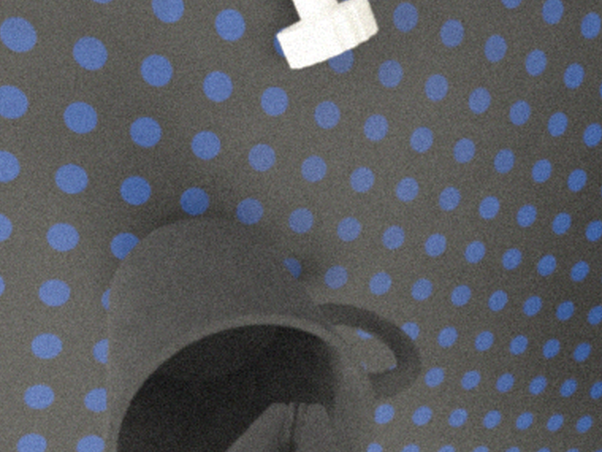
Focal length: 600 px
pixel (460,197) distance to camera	30.6 centimeters
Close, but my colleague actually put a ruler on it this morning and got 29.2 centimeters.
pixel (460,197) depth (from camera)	29.2 centimeters
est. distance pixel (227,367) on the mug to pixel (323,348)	7.4 centimeters
